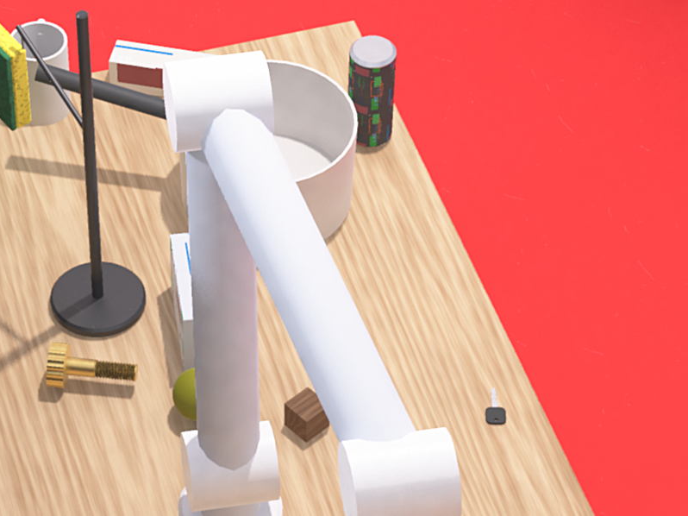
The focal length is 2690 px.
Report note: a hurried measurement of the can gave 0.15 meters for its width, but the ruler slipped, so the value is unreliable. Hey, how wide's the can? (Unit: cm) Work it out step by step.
Distance from the camera ≈ 306.3 cm
Edges: (348, 90), (393, 92)
Apparent size = √((393 - 348)² + (92 - 90)²) = 45 px
Real size = distance from the camera · apparent size / focal length = 306.3 · 45 / 2690 = 5.1 cm
